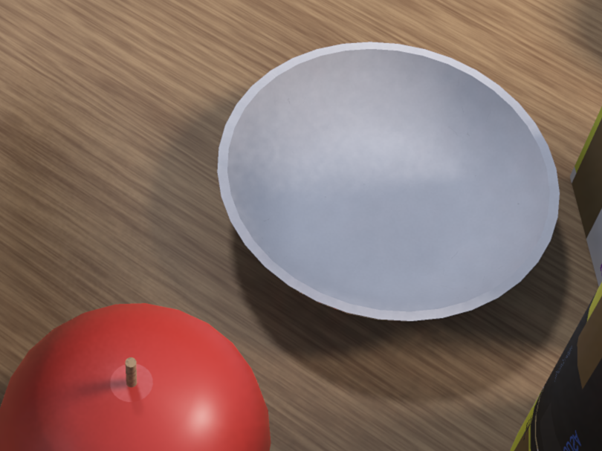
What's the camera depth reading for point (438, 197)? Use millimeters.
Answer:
404 mm
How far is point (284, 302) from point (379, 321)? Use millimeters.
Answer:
29 mm
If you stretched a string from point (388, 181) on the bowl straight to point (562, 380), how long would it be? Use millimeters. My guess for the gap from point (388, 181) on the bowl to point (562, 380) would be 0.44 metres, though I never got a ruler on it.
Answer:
121 mm
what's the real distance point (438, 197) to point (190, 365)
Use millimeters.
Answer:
135 mm
